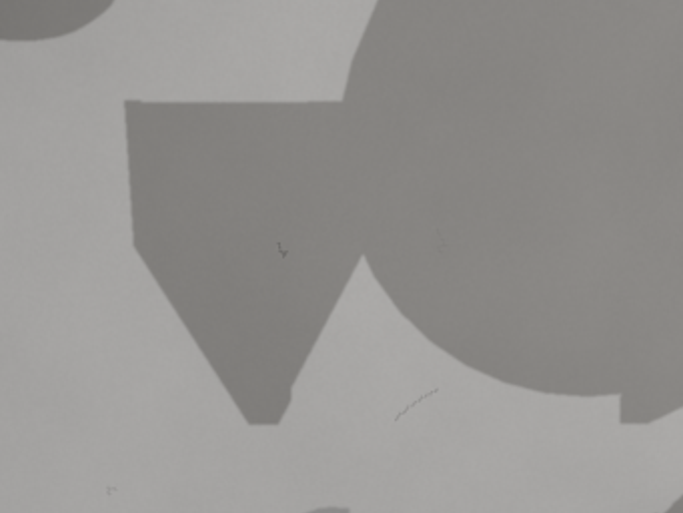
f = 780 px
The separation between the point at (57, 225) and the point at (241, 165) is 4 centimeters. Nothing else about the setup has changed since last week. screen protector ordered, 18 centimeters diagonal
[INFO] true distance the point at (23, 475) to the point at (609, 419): 13 centimeters.
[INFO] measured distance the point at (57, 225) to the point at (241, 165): 4 centimeters.
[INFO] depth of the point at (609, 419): 16 centimeters.
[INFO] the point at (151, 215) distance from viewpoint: 17 centimeters.
